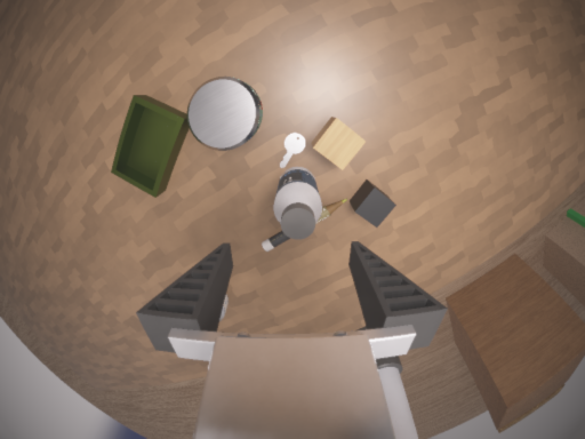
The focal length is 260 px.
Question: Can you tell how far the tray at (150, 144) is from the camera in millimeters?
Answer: 300

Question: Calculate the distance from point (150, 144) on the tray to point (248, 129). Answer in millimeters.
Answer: 148

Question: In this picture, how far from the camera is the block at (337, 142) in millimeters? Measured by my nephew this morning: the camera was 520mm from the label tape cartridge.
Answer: 263

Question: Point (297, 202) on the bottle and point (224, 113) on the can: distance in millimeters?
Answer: 131

